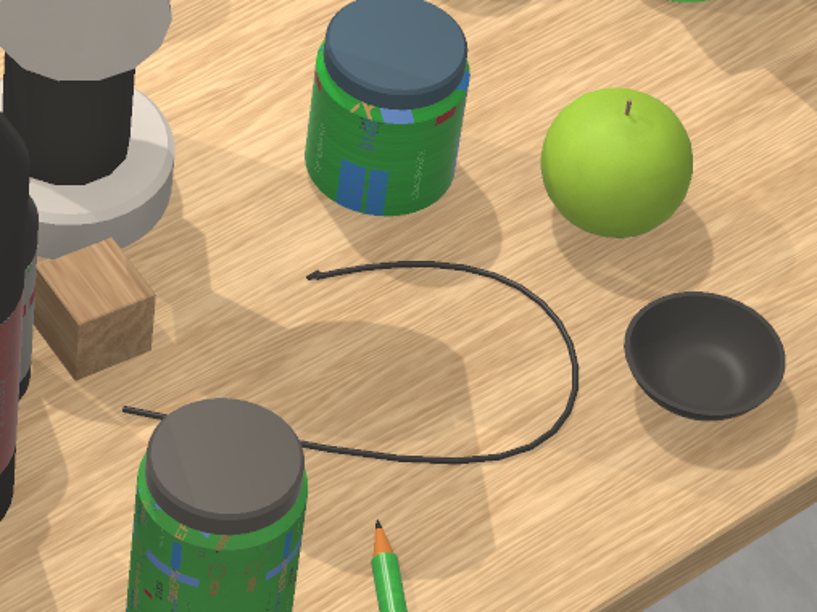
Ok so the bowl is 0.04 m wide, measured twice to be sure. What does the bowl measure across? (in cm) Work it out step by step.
Actual size = 4.0 cm (as stated)
Answer: 4.0 cm
